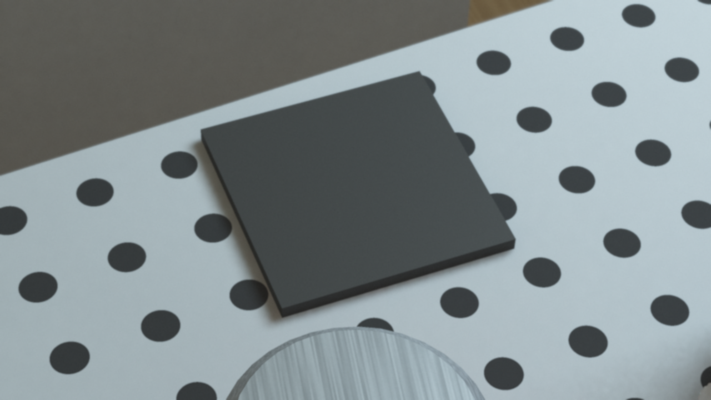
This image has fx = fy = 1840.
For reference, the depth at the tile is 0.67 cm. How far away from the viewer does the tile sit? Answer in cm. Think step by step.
0.67 cm can't be right, so I'll go by the picture.
Physical span: about 9.0 cm
Endpoints: (239, 224), (468, 156)
Span in pixels = sqrt((468 - 239)^2 + (224 - 156)^2) = 239 px
Depth = focal length * physical span / span in pixels = 1840 * 9.0 / 239 = 69.3 cm
